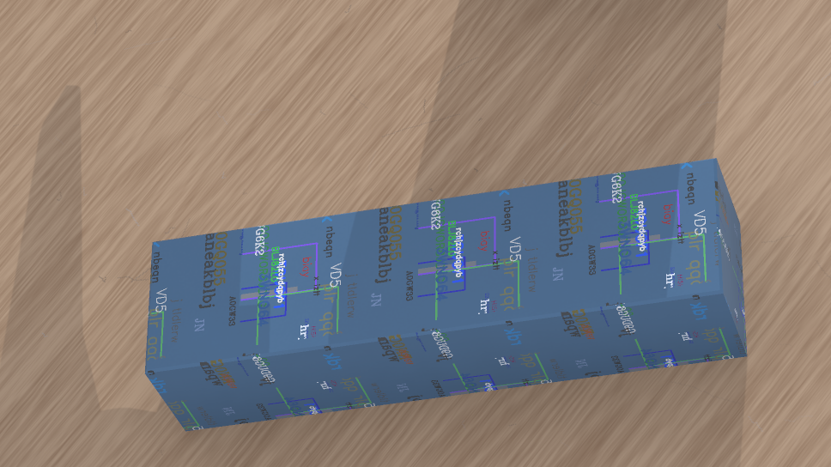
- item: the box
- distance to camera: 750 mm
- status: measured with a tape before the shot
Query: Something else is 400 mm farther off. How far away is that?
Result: It works out to 1150 mm.
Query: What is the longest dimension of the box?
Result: 143 mm.
